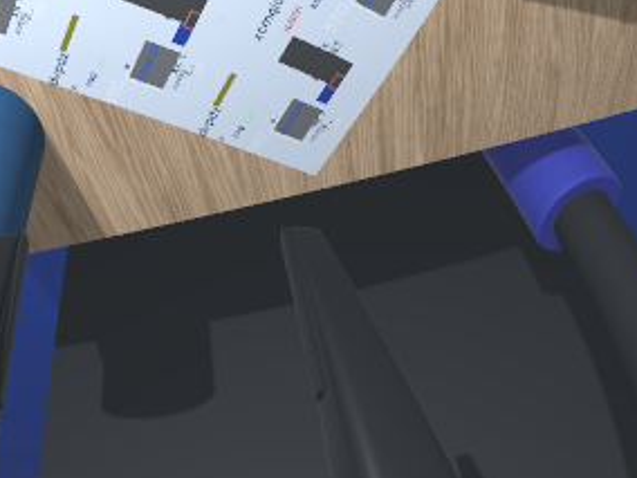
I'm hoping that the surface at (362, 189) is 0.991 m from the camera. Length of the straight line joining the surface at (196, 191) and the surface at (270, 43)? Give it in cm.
~12 centimeters
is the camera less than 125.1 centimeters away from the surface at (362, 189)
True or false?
True
